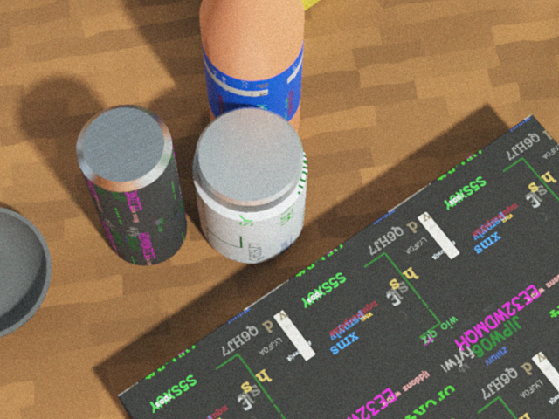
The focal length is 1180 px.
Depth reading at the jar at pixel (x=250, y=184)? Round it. Approx. 0.67 m.
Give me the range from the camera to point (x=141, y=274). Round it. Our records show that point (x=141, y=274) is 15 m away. 15 m can't be right. It looks like about 0.76 m.
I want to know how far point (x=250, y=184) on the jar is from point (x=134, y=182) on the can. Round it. Approx. 0.07 m.
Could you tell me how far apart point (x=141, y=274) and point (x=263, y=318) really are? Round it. Approx. 0.1 m.
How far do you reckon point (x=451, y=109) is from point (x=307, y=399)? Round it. Approx. 0.24 m.
